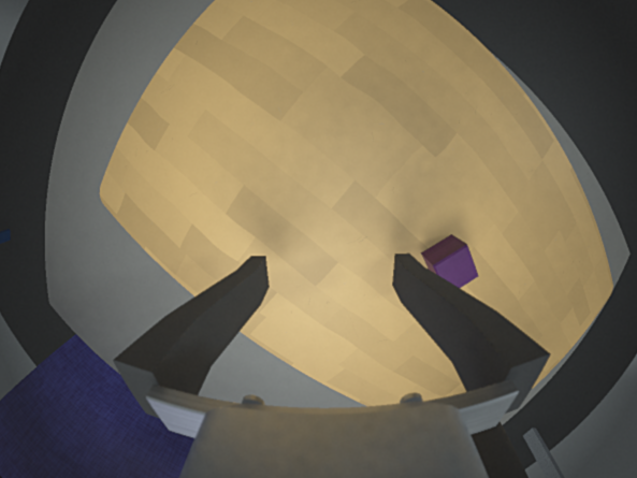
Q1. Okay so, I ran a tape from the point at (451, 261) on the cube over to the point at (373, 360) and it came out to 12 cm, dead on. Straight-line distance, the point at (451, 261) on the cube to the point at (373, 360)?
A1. 12 cm

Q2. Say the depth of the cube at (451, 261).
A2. About 15.2 cm

